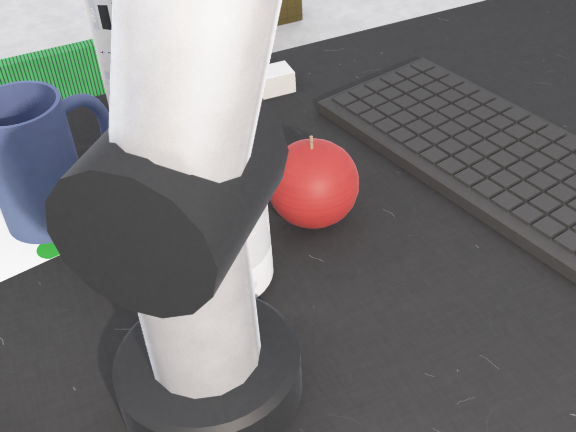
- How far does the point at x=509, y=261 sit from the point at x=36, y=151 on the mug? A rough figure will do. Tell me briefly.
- Straight line: 13 in.
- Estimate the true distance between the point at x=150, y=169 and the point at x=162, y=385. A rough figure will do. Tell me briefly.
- My estimate is 6 in.
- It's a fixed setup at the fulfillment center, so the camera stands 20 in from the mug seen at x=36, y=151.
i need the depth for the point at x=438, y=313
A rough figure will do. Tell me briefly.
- 19 in.
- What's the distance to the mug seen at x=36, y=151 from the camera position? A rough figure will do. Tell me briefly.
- No need to estimate: it's 20 in.
